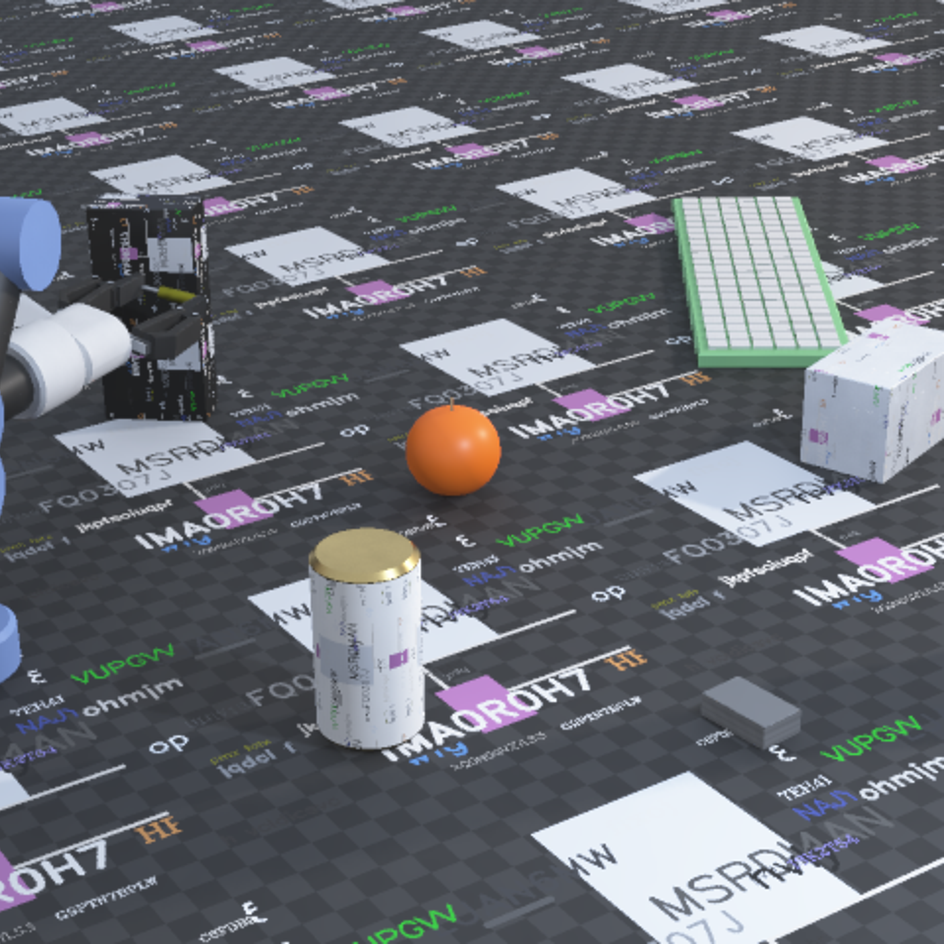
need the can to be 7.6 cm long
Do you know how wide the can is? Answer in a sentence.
The can measures 6.4 cm across.
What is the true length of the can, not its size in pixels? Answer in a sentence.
Along its longest axis, the can measures 13.2 cm.
